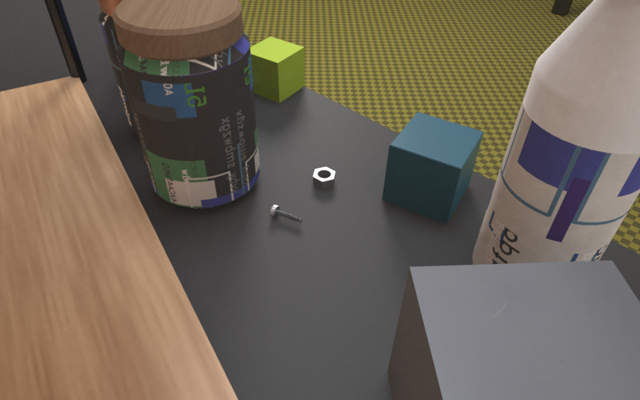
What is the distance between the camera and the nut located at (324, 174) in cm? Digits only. 31.1
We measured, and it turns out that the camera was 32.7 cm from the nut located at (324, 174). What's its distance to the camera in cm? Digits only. 32.7
